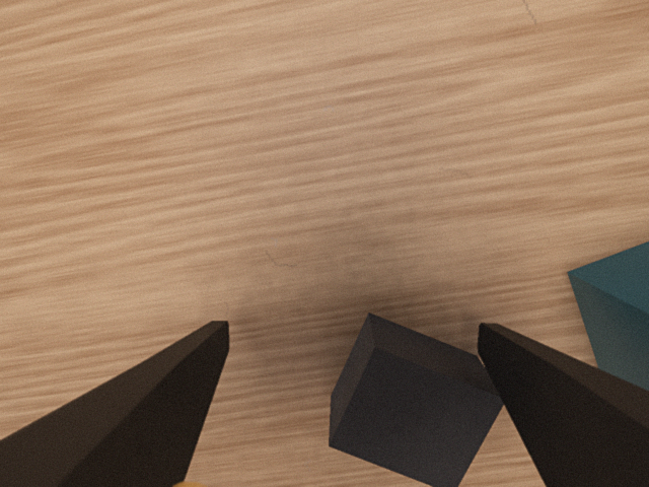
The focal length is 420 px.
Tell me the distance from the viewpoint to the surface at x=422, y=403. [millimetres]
105 mm
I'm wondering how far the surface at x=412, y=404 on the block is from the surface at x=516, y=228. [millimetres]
56 mm
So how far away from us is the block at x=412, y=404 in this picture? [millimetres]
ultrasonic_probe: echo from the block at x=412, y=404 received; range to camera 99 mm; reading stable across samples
99 mm
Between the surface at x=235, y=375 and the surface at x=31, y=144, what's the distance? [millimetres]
84 mm
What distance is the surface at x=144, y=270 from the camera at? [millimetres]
118 mm
